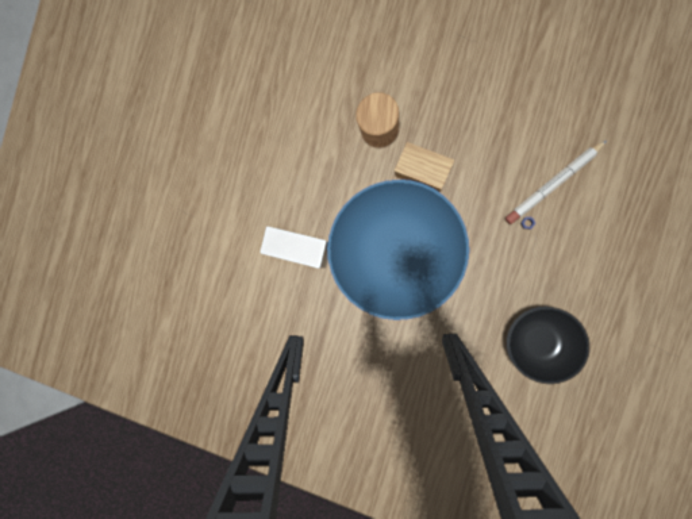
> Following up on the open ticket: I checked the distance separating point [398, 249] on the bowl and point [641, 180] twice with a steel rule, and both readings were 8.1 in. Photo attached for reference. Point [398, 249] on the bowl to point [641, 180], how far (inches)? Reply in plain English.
8.1 in
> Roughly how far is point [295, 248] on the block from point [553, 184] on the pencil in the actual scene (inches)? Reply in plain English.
8.8 in
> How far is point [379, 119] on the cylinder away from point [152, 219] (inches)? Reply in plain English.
9.7 in
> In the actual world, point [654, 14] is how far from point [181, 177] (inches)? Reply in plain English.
I get 17.4 in.
